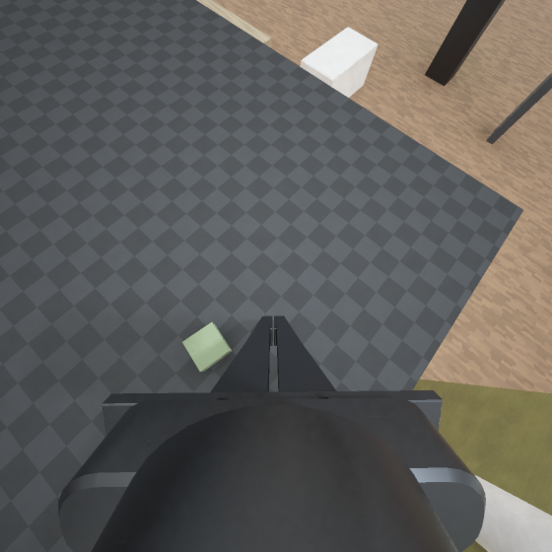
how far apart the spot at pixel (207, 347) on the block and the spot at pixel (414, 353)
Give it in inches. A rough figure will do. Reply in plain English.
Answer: I get 7 inches.
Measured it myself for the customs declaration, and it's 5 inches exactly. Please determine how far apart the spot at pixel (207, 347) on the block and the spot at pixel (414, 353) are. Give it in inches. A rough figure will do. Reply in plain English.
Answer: 5 inches, as you mentioned.
